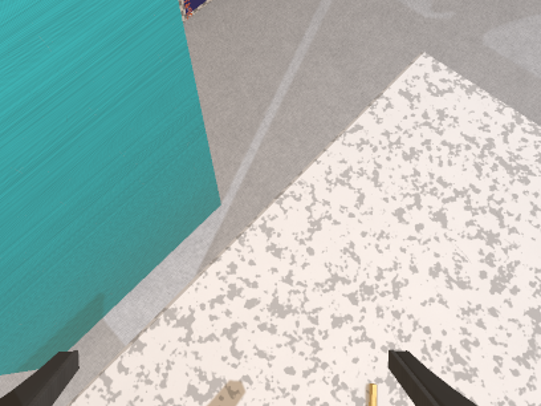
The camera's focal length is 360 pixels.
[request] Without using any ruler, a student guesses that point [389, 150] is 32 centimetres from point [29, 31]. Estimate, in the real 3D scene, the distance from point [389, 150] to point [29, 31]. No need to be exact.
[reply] 34 centimetres
